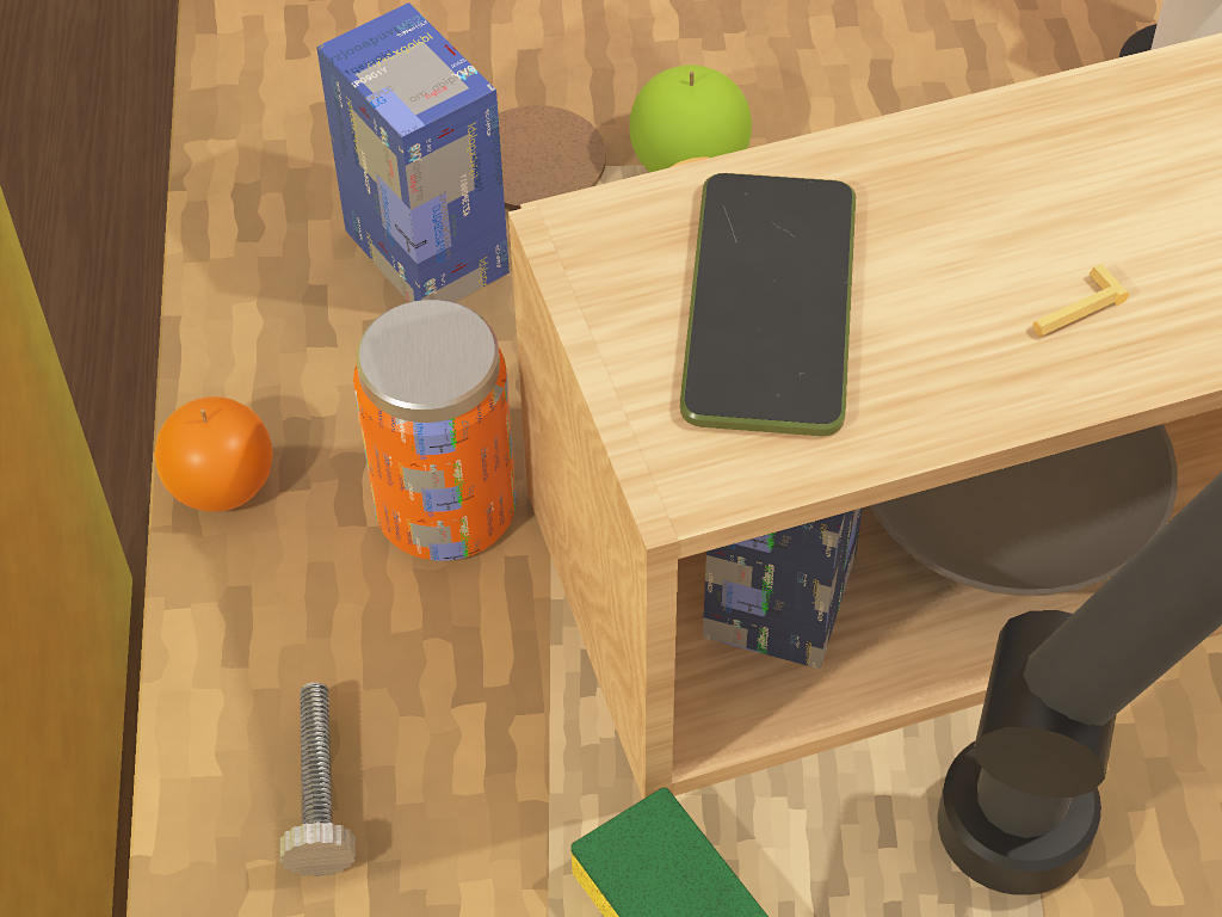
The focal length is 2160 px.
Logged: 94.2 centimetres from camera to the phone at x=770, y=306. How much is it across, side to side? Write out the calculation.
Depth = 94.2 cm, as given
Edge pixels: (691, 299), (850, 309)
Size in pixels = √((850 − 691)² + (309 − 299)²) = 159 px
True size = depth × size in pixels ÷ focal length = 94.2 × 159 ÷ 2160 = 6.9 cm
